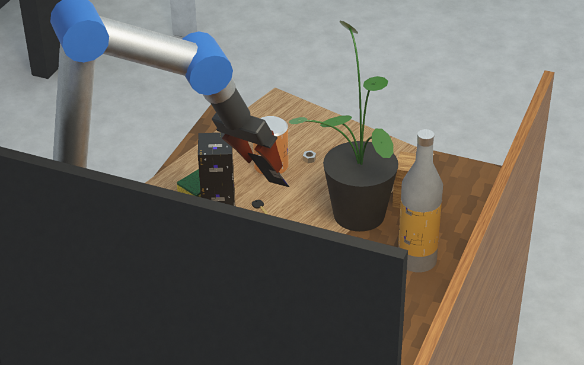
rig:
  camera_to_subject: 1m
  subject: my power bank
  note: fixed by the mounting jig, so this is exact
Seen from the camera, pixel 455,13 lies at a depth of 4.45m.
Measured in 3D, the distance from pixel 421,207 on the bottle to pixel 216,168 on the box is 0.4m.
